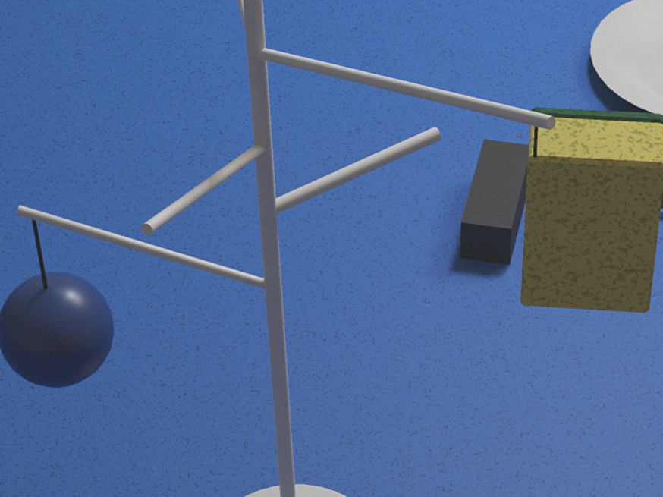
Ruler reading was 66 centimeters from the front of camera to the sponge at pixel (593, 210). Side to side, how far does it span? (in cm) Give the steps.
Distance = 66.0 cm (your figure)
Endpoints: (526, 206), (660, 213)
Size in pixels = sqrt((660 - 526)^2 + (213 - 206)^2) = 134 px
Focal length ≈ 2020 px
Physical size = distance * size in pixels / focal length = 66.0 * 134 / 2020 = 4.4 cm
